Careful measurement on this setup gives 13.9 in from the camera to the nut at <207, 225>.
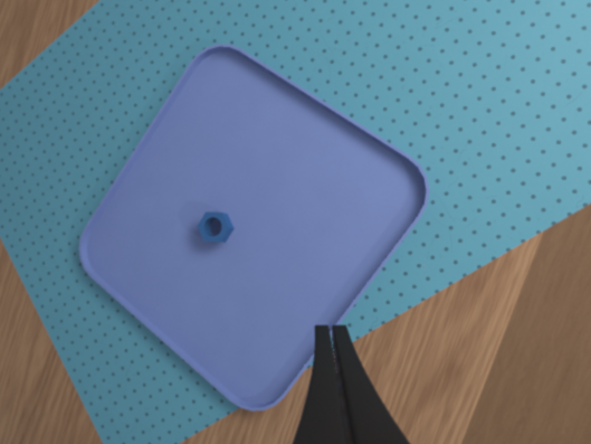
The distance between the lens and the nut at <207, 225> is 13.9 in.
